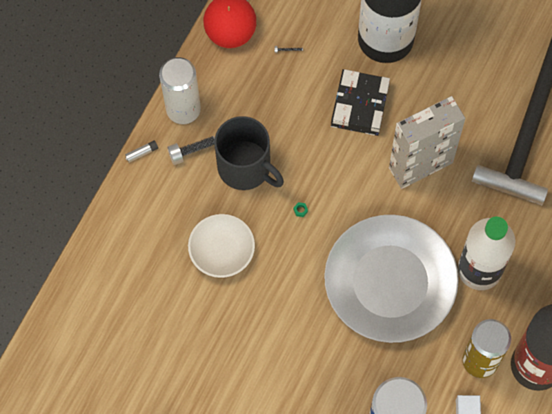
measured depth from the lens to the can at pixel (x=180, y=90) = 219 cm
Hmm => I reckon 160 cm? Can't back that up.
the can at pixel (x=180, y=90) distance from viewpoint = 219 cm
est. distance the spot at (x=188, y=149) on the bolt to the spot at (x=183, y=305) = 24 cm
